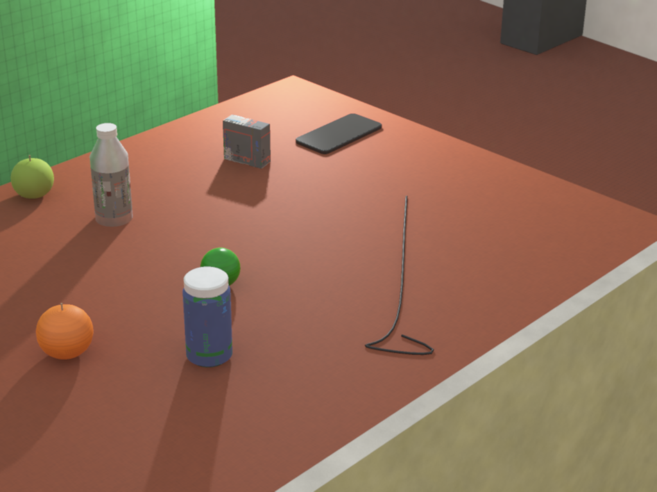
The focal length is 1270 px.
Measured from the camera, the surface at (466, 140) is 370 cm away.
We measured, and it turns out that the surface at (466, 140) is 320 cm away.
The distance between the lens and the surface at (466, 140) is 320 cm.
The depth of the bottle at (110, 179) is 167 cm.
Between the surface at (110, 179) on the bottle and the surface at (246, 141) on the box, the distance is 25 cm.
